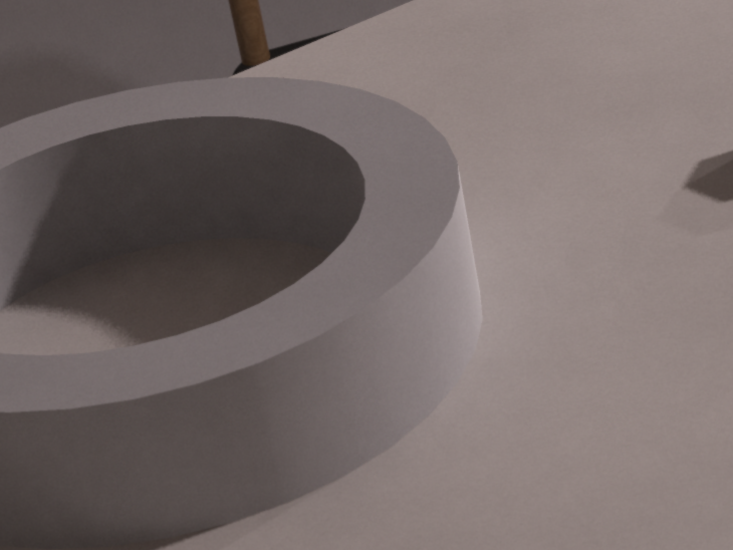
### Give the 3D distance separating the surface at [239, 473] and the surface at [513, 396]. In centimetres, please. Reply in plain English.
Straight line: 4.6 centimeters.

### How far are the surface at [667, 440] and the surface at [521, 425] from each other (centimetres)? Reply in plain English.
About 2.3 centimeters, straight-line.

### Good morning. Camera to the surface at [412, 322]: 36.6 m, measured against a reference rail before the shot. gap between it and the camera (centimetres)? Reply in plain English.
It looks closer to 36.6 centimeters, so I'd double-check that 36.6 m.

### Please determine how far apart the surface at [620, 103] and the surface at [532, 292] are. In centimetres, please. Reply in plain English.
approx 6.7 centimeters

